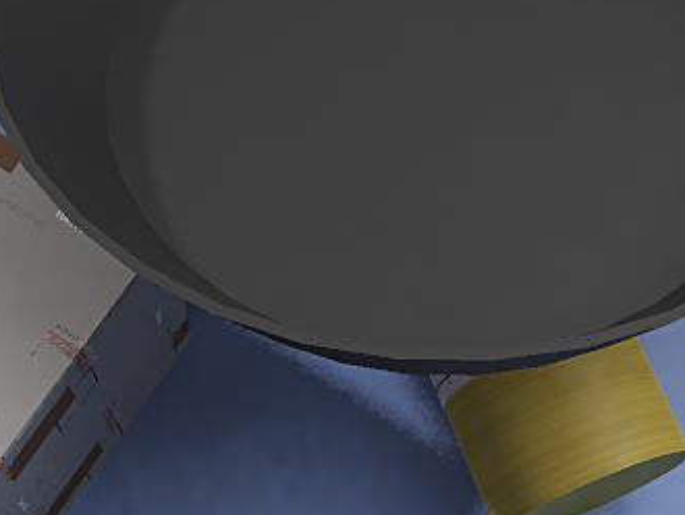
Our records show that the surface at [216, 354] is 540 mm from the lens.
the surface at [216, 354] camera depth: 540 mm.
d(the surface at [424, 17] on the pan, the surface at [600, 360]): 109 mm.
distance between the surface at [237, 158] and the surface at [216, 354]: 96 mm.
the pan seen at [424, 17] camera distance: 491 mm.
